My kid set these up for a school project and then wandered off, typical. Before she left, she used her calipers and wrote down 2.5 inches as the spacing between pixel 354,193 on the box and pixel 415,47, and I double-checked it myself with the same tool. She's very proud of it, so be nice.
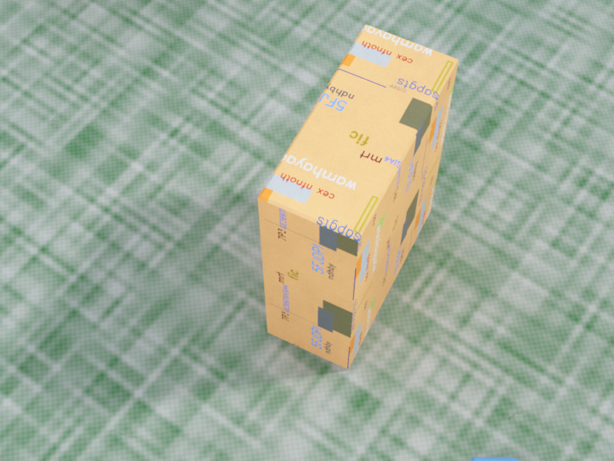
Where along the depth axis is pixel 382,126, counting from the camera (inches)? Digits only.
14.1

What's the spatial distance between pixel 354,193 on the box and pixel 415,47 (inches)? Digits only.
2.5

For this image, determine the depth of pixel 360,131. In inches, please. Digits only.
14.1

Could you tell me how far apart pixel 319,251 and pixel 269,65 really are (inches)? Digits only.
6.6

